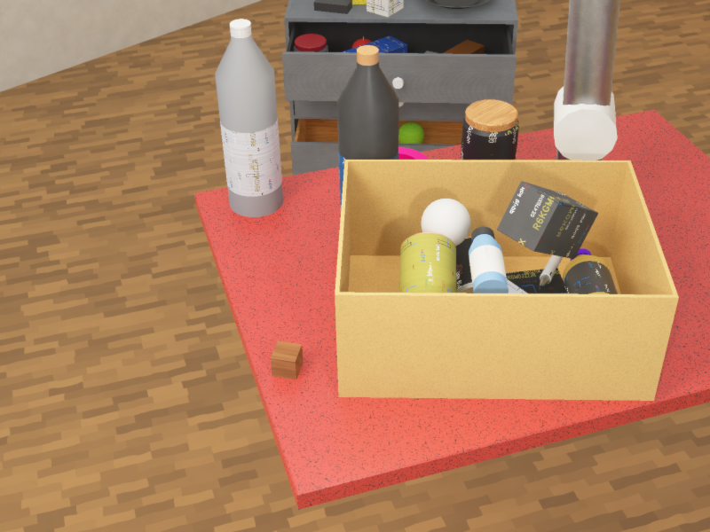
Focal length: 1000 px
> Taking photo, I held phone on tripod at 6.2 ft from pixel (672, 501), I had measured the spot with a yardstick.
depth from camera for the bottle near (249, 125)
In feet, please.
4.2
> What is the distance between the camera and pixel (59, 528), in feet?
6.1
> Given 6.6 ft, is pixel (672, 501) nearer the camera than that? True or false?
True.
